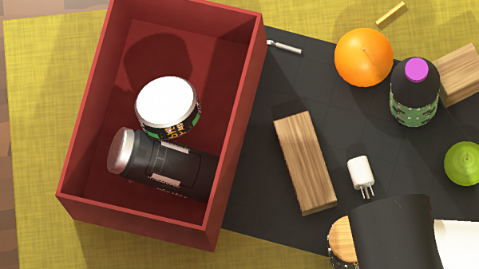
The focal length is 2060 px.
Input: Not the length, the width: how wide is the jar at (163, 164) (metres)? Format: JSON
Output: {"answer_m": 0.07}
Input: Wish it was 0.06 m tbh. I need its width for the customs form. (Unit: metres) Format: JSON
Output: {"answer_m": 0.07}
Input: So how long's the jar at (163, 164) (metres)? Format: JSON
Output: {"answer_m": 0.15}
